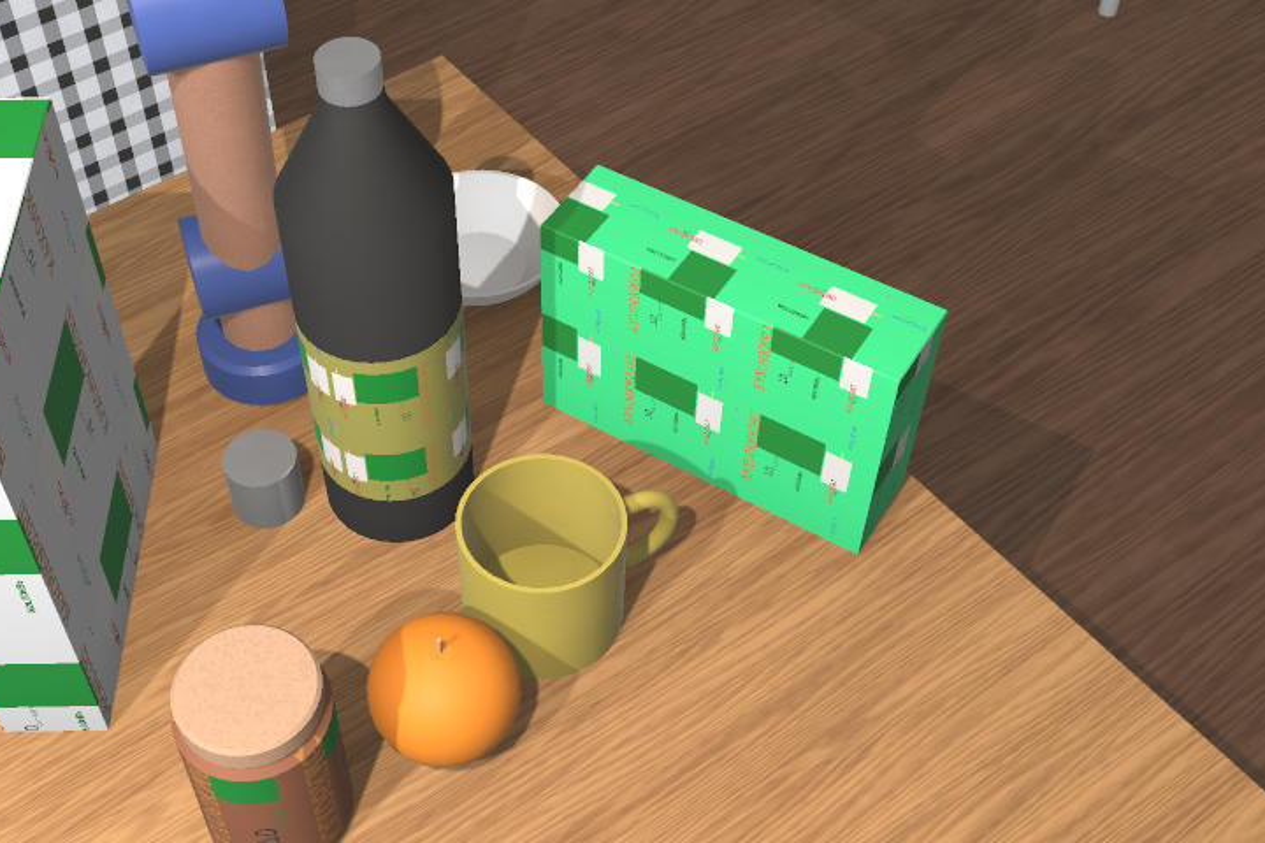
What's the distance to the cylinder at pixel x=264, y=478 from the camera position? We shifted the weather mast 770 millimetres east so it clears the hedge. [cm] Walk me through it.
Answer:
Actual size ≈ 5.8 cm
Opposite edges: (253, 430), (273, 528)
Size in pixels = sqrt((273 - 253)^2 + (528 - 430)^2) = 100 px
Focal length ≈ 1620 px
Distance = focal length * actual size / size in pixels = 1620 * 5.8 / 100 = 94.0 cm
